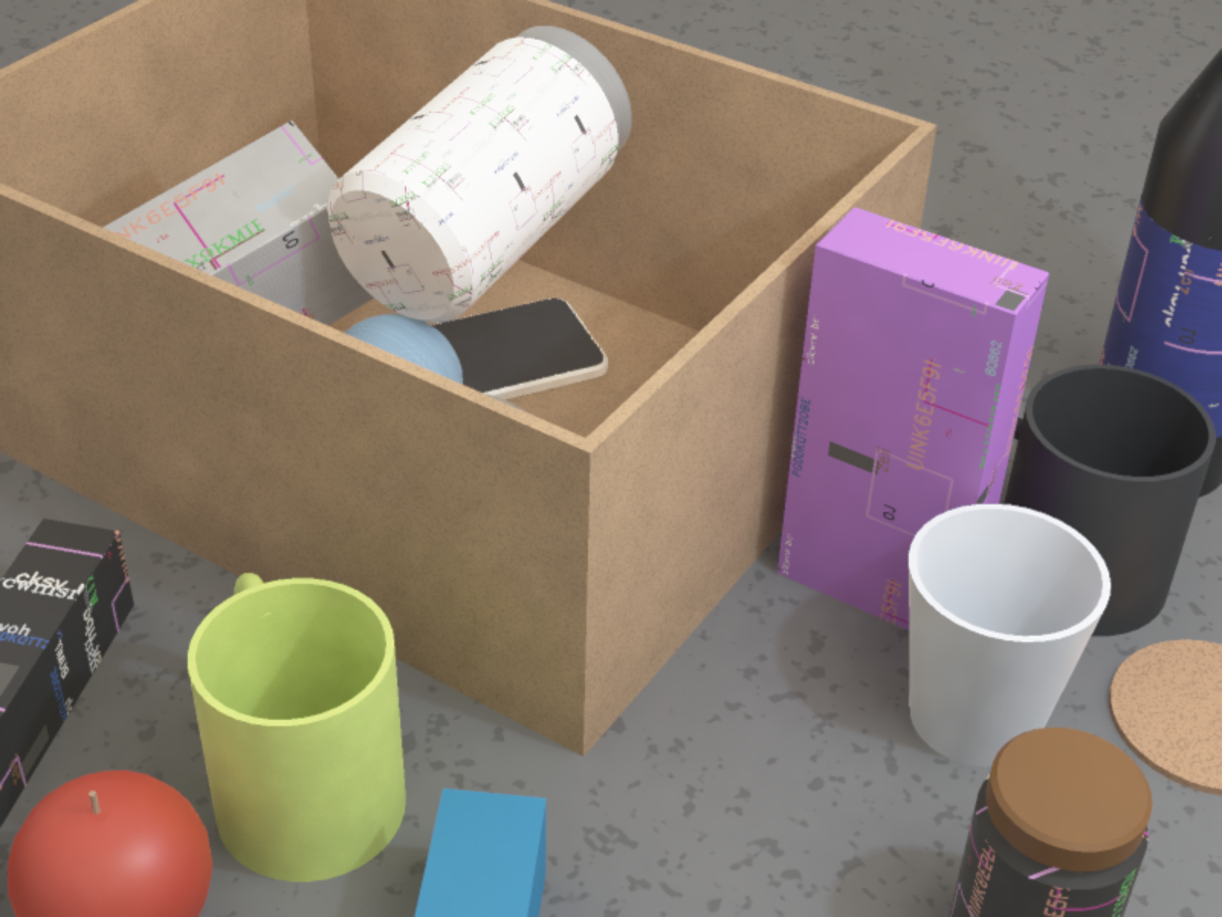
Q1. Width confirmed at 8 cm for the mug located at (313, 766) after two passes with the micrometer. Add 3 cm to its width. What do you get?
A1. That would be 11 cm.

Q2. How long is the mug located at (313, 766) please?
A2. 13 cm.

